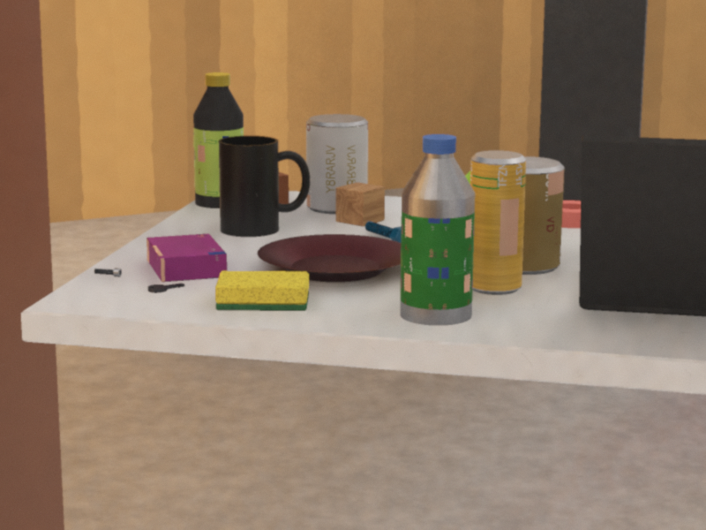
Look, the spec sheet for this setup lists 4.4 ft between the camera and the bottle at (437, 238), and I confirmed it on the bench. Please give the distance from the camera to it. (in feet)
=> 4.4 ft
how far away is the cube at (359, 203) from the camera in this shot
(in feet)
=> 5.7 ft
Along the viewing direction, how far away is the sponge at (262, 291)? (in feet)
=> 4.6 ft
